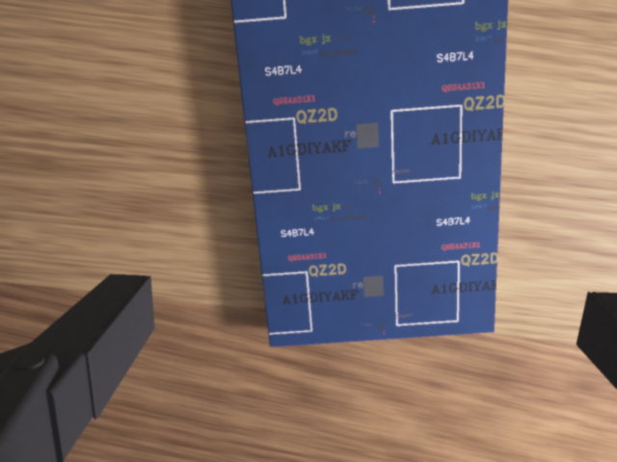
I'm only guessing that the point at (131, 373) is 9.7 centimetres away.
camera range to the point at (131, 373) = 41.5 centimetres
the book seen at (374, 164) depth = 33.4 centimetres
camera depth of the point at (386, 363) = 41.2 centimetres
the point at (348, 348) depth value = 40.8 centimetres
